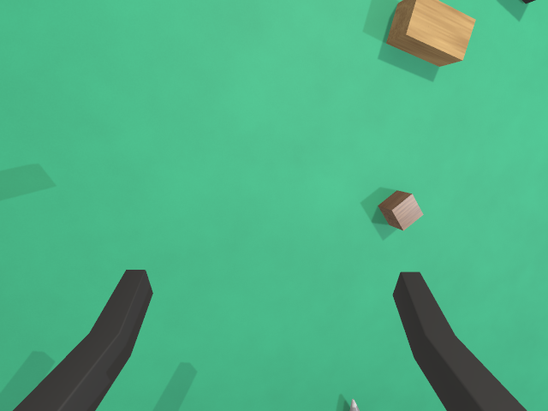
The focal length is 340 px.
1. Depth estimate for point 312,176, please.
0.243 m
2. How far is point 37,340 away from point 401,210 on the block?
0.255 m
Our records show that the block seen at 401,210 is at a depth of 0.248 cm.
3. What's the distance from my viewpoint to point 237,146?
0.225 m
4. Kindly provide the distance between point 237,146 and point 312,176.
0.057 m
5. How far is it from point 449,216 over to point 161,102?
0.238 m
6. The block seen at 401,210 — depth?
About 0.248 m, going by the photo. Is 0.248 cm a typo?
